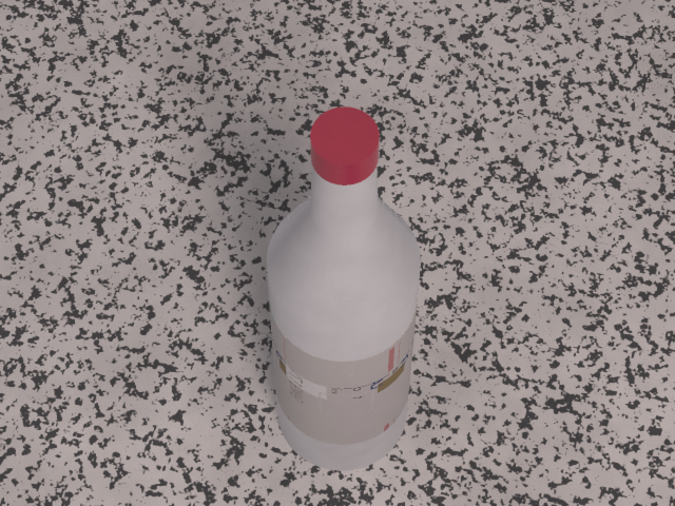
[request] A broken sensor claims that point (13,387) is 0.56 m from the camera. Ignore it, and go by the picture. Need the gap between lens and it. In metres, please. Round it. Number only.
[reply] 1.02
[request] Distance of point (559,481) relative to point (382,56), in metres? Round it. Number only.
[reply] 0.31
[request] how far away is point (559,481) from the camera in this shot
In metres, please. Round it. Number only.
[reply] 0.99
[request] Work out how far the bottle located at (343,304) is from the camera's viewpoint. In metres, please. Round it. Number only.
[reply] 0.82
